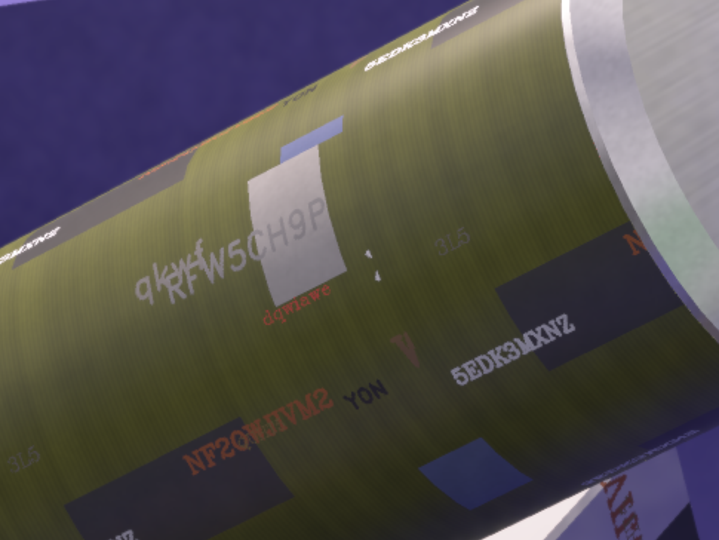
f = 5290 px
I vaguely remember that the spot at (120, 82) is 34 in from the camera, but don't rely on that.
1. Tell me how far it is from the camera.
Roughly 28 in.
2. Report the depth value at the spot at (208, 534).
Roughly 22 in.
